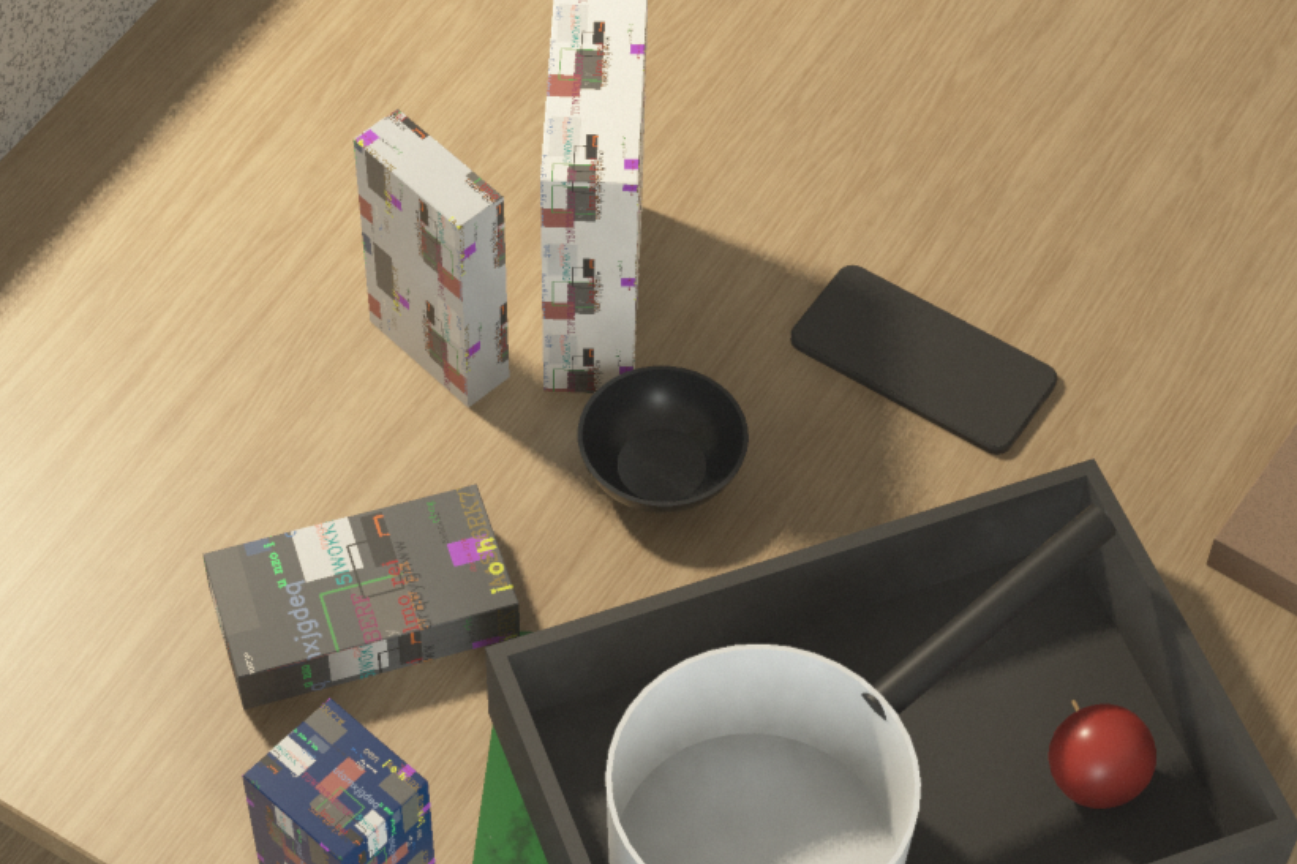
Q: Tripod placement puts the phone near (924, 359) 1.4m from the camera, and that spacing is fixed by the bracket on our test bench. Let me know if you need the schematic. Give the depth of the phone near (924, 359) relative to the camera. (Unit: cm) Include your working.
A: Distance from the camera ≈ 140.0 cm, as given
So the depth is 140.0 cm.
